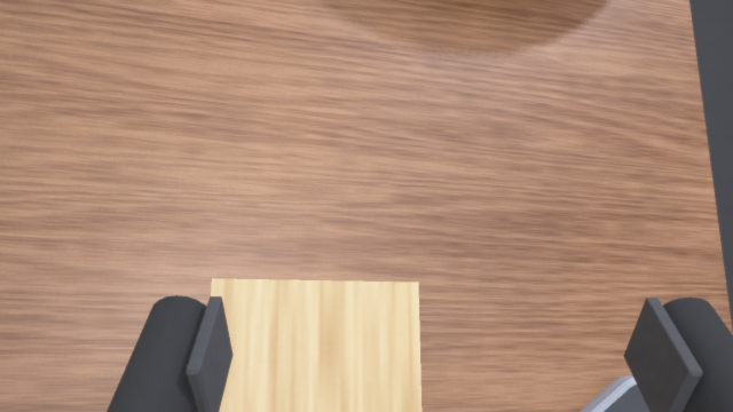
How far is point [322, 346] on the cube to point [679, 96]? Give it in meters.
~0.188 m
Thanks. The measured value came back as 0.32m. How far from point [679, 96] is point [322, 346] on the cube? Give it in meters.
It's 0.32 m, as stated.
